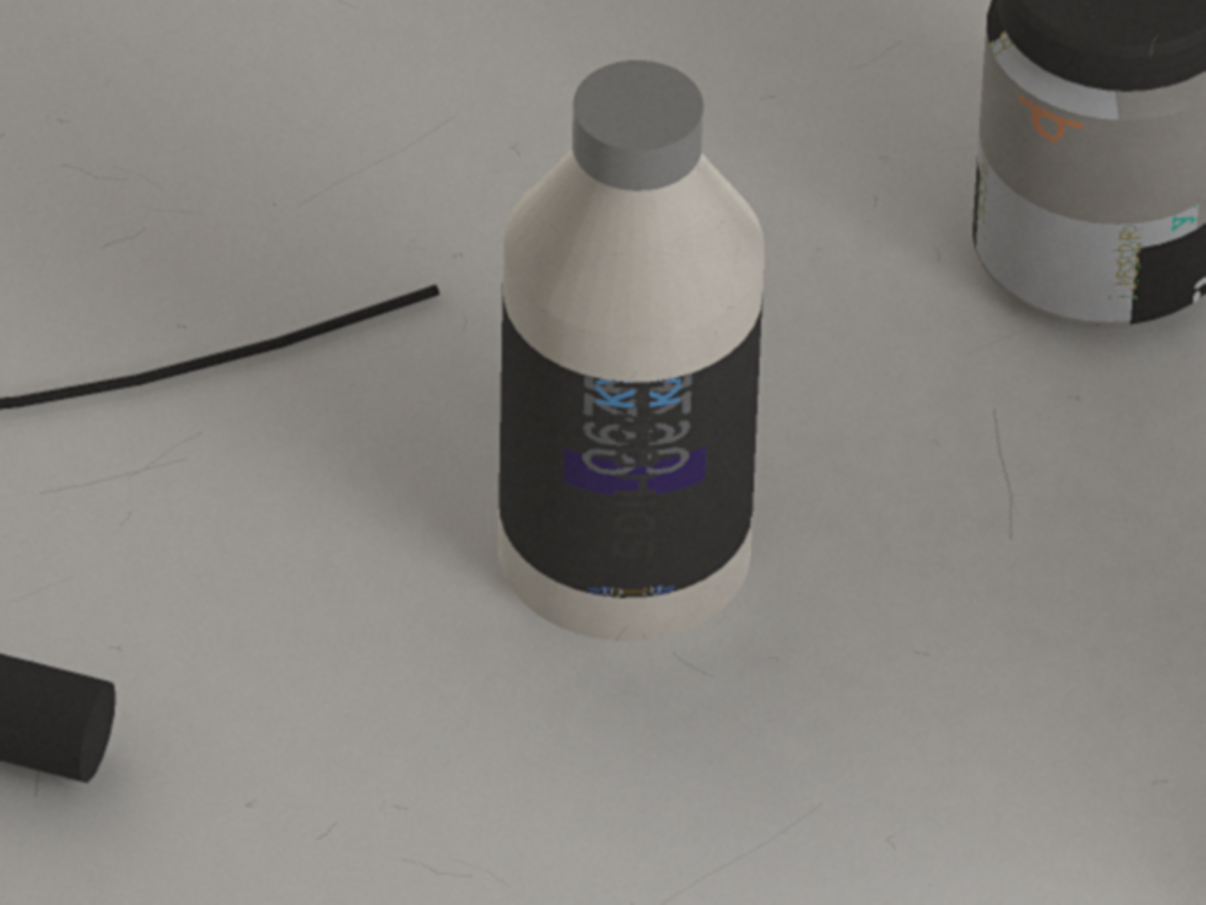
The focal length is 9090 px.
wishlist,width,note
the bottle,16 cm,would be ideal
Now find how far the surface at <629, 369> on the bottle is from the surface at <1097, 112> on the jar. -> approximately 15 cm
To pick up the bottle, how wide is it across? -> approximately 6 cm
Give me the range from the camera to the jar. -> approximately 218 cm
